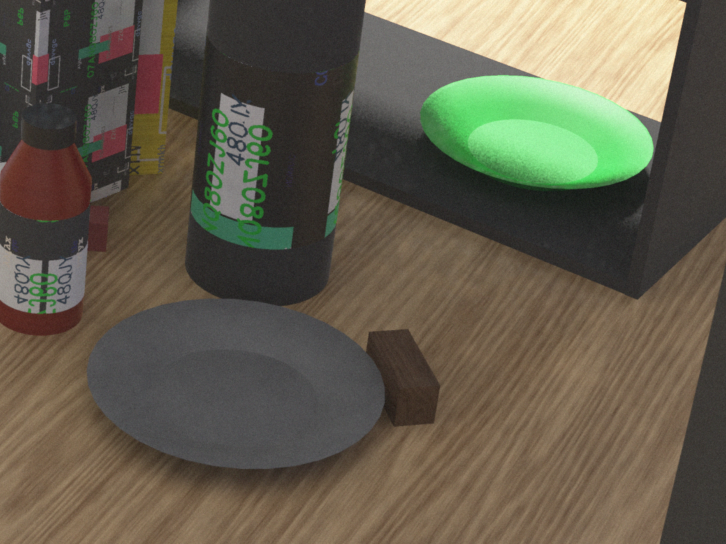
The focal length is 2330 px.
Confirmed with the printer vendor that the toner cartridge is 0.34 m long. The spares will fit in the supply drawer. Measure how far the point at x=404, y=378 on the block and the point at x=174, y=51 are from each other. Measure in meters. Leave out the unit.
0.43

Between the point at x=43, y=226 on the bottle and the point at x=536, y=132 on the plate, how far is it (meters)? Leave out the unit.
0.42

